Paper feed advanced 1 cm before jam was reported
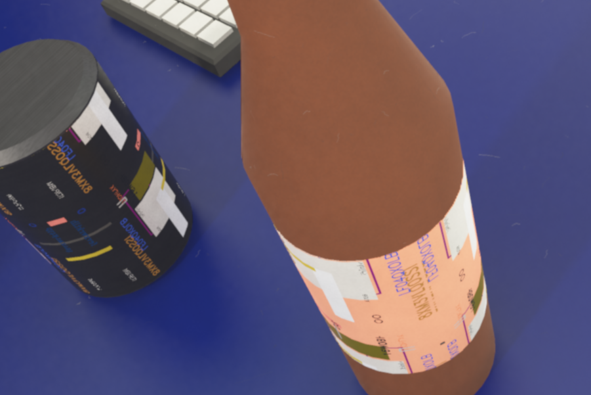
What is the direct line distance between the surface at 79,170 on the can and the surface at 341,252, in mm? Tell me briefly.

146 mm

